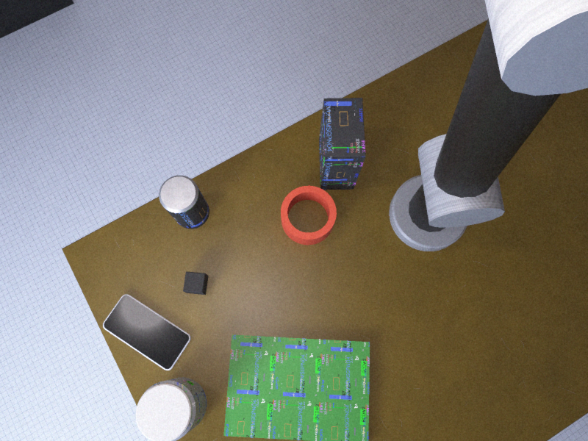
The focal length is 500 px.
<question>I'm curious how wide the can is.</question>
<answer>The can measures 2.4 inches across.</answer>
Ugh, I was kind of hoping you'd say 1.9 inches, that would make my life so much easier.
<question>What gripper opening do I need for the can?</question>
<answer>In reality, the can is 2.4 inches wide.</answer>
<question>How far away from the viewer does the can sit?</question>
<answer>In camera coordinates, the can has a depth of 32.5 inches.</answer>
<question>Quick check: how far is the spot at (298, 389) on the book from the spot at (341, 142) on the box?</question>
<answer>Taking depth into account, the spot at (298, 389) on the book and the spot at (341, 142) on the box are 16.6 inches apart.</answer>
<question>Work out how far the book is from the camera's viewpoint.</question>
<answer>The range from the camera to the book is 33.7 inches.</answer>
